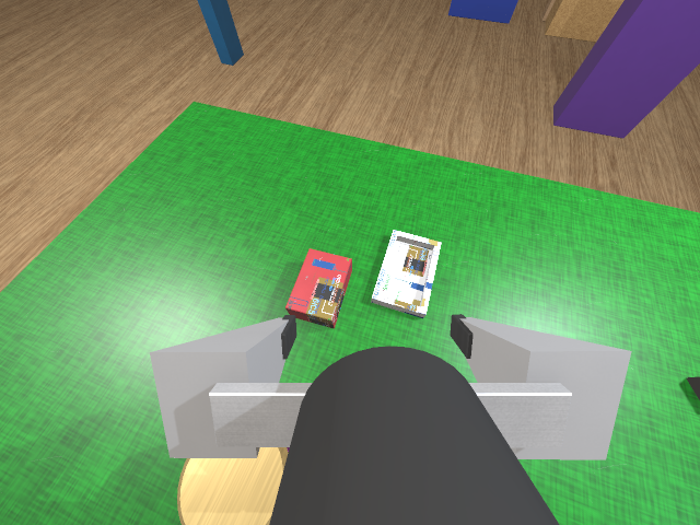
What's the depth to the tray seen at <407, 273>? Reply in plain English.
It's 36.3 cm away.

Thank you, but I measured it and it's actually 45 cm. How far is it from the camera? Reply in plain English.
It's 45 cm away.

